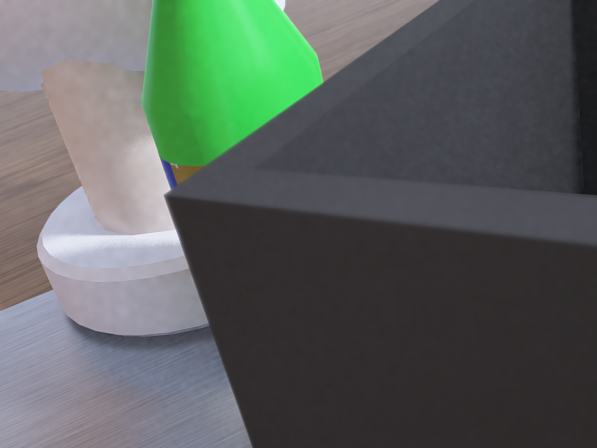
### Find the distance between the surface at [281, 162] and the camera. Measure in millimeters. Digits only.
138

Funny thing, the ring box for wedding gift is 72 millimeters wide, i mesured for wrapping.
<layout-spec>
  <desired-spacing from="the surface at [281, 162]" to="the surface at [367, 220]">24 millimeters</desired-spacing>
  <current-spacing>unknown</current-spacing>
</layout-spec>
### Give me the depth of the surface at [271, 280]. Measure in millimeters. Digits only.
126

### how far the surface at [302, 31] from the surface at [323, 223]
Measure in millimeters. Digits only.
642

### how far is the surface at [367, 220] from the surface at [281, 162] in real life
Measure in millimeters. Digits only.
36

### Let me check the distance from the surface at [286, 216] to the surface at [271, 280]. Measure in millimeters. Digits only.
15

